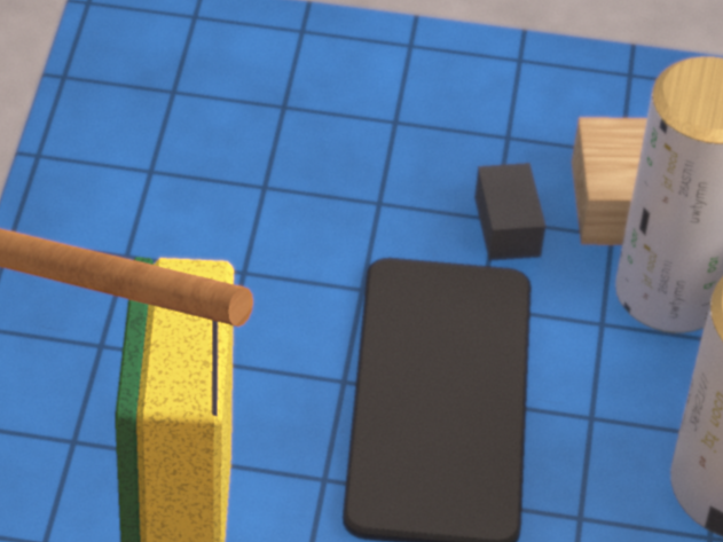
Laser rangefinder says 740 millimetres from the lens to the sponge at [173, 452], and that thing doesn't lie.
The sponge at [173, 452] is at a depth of 740 millimetres.
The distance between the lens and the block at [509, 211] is 1279 millimetres.
